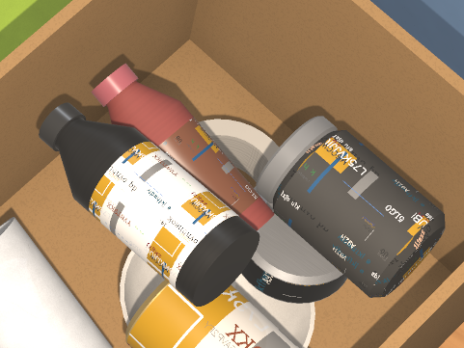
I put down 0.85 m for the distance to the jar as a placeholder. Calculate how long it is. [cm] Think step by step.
Depth ≈ 129.2 cm
Edge pixels: (281, 145), (418, 265)
Span in the image = √((418 − 281)² + (265 − 145)²) = 182 px
Focal length ≈ 1990 px
True span = depth × span in the image ÷ focal length = 129.2 × 182 ÷ 1990 = 11.8 cm
